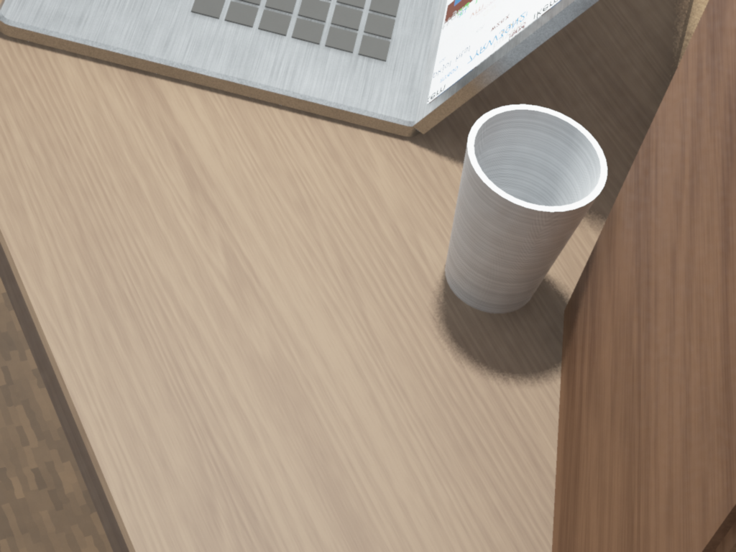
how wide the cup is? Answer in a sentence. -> It's about 6 cm across.
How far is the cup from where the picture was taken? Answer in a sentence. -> The depth is 75.4 cm.
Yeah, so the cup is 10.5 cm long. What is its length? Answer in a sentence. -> You said it's 10.5 cm.
